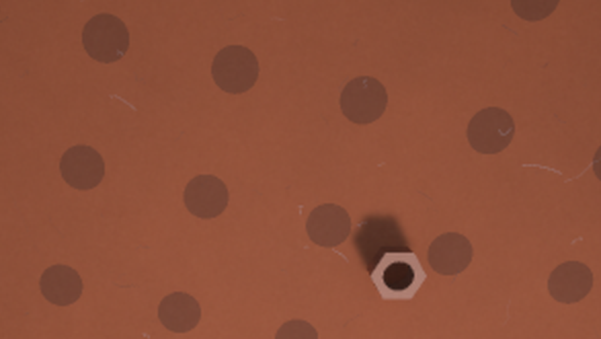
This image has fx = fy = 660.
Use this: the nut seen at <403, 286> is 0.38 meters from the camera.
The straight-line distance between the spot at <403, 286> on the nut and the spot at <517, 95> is 0.12 meters.
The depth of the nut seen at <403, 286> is 0.38 meters.
